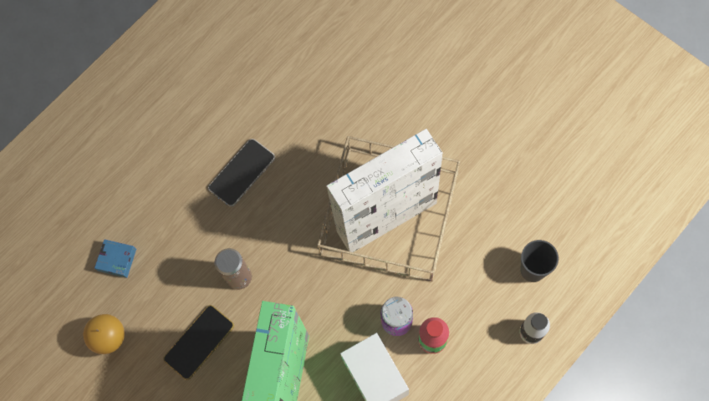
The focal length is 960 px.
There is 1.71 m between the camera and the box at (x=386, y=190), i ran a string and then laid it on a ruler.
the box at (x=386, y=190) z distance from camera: 1.71 m
